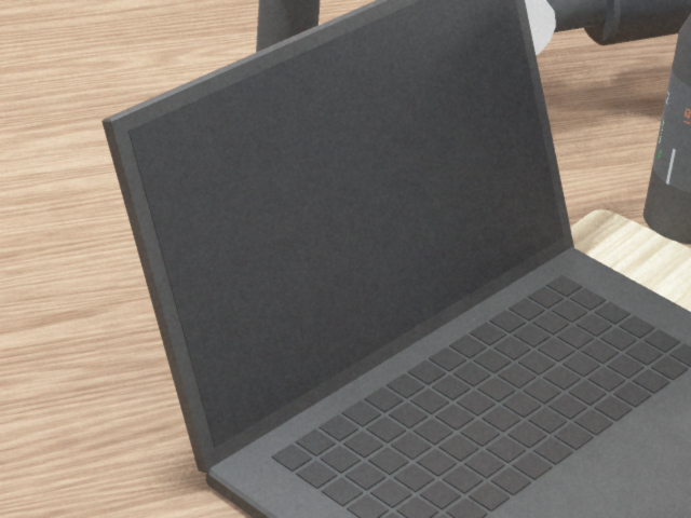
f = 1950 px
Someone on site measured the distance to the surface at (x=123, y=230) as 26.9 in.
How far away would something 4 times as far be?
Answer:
107.6 in
